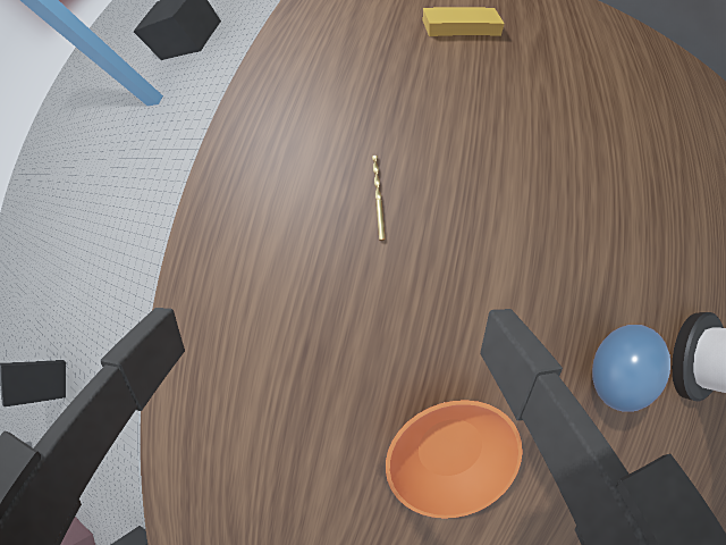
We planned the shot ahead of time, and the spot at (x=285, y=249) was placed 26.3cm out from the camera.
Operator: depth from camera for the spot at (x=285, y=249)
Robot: Depth: 26.3cm.
